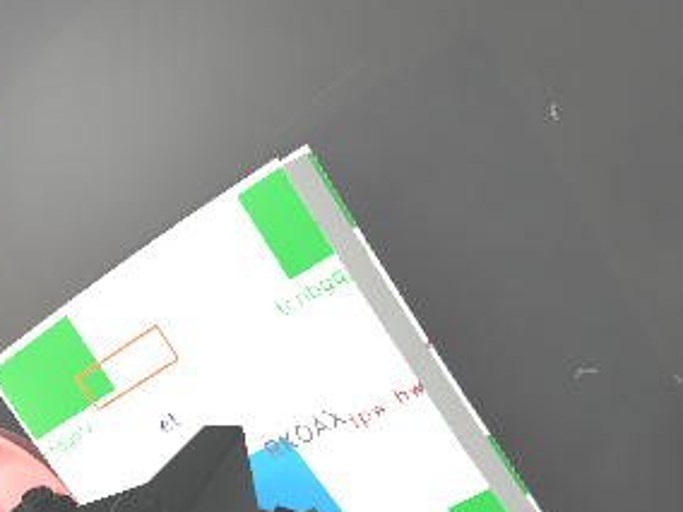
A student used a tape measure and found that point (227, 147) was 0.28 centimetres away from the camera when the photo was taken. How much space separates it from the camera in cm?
I think there's been a mix-up: it looks like 23.3 centimetres, not 0.28 centimetres.

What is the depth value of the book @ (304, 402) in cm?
21.1 centimetres.

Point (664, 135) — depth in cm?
20.7 centimetres.

